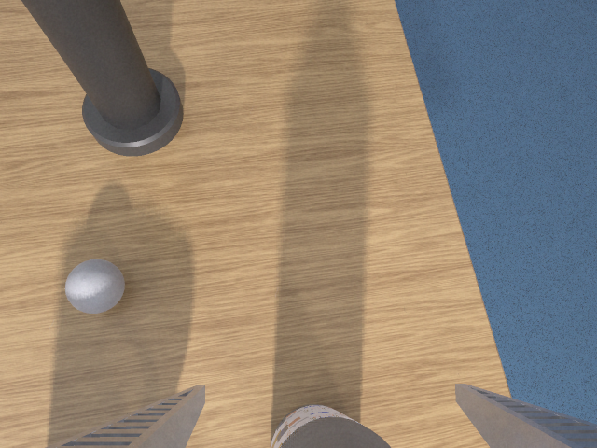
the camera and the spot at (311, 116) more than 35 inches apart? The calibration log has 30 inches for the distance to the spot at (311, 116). no
